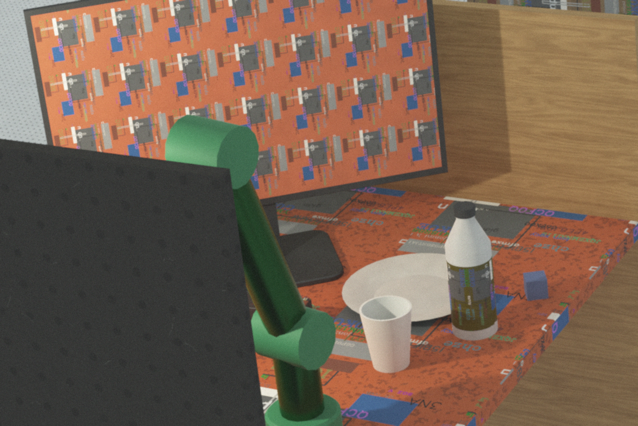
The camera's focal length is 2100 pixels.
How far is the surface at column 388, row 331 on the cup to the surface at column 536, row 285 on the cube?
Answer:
~0.28 meters
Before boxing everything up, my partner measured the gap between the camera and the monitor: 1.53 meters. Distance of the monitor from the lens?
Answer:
The depth is 1.53 meters.
